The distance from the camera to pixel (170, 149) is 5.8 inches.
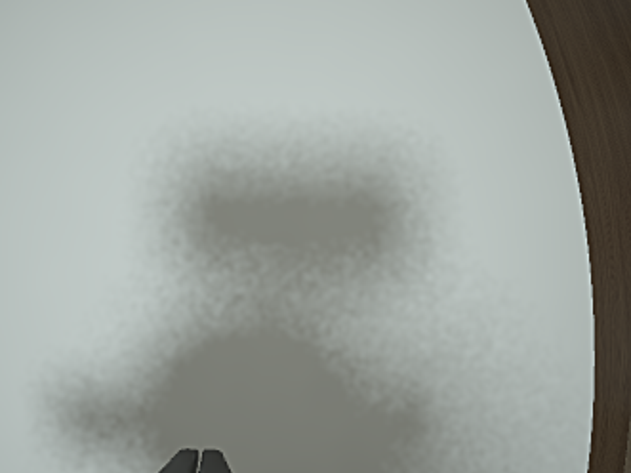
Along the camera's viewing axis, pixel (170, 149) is 5.8 inches out.
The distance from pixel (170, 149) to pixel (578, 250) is 6.5 inches.
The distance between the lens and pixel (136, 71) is 5.9 inches.
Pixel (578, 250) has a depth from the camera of 6.5 inches.
